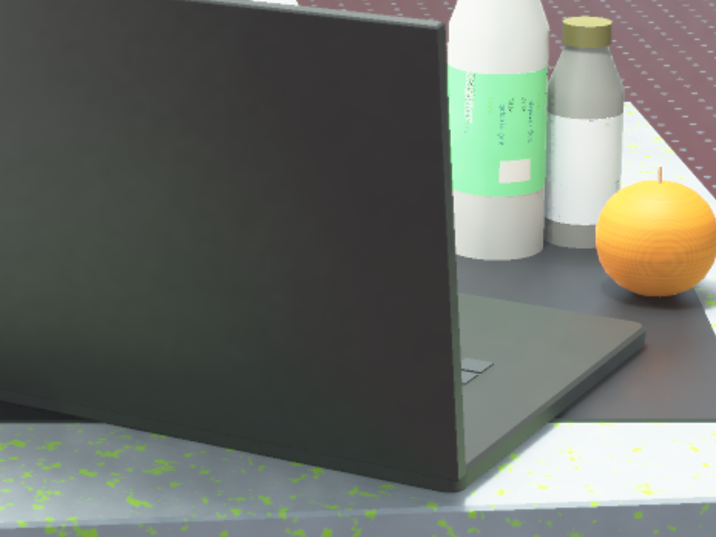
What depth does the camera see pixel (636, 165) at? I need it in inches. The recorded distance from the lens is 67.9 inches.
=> 67.9
